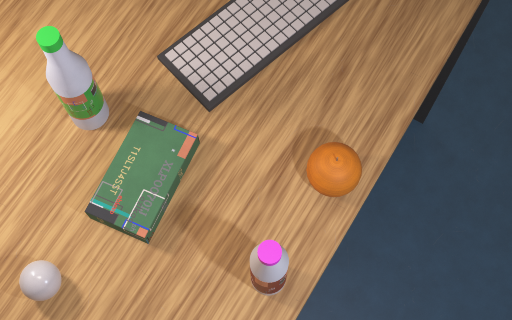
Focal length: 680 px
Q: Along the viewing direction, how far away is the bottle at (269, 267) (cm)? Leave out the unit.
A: 84.8
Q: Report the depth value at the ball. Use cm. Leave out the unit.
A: 93
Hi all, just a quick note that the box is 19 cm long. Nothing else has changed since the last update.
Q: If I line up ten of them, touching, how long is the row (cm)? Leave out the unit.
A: 190
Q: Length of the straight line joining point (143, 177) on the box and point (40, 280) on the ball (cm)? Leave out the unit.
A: 21.5
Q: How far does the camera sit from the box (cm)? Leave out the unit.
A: 106.1
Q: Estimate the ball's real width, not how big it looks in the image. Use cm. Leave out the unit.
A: 5.9
